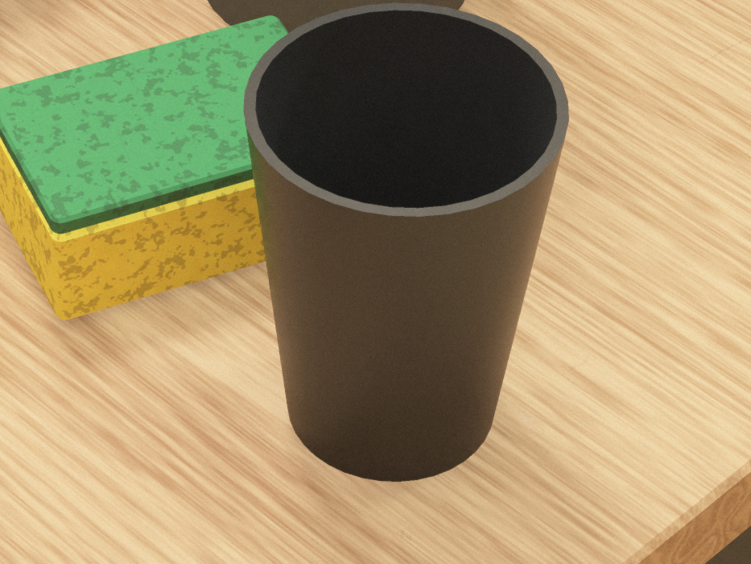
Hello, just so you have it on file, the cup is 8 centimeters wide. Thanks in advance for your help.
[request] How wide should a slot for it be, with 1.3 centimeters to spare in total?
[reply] 9.3 centimeters
